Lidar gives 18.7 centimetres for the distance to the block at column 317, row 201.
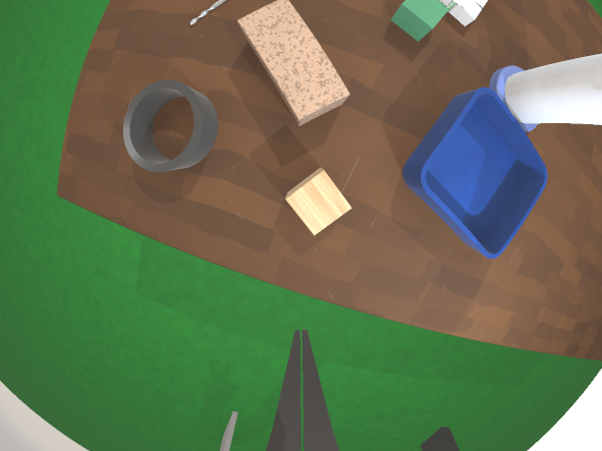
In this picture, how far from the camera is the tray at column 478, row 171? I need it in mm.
about 210 millimeters

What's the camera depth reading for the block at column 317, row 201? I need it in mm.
187 millimeters

